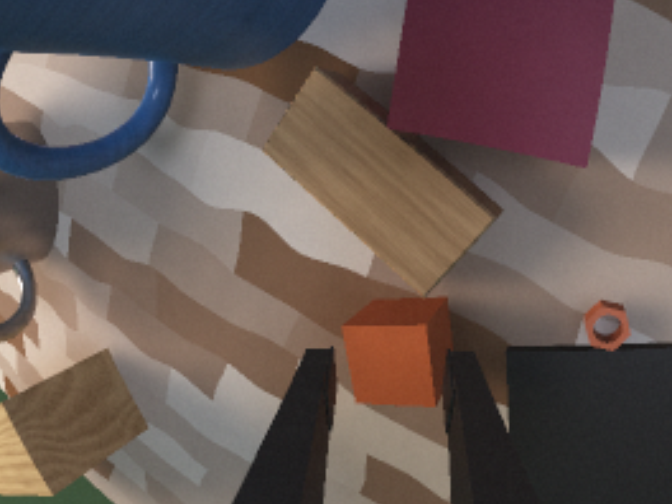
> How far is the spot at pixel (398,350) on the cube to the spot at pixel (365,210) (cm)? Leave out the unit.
4.1
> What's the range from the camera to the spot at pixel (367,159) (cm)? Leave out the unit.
13.4
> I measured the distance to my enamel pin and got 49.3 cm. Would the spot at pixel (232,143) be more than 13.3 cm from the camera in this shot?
Yes.
